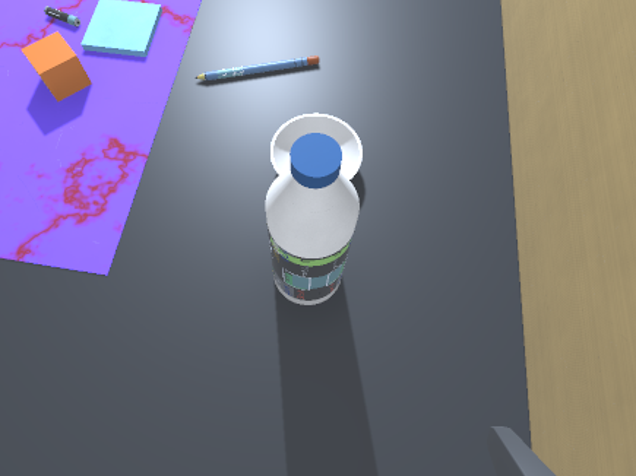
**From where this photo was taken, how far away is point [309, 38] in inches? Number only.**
22.7

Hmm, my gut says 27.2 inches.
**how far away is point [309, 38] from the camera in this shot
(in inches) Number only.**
22.7

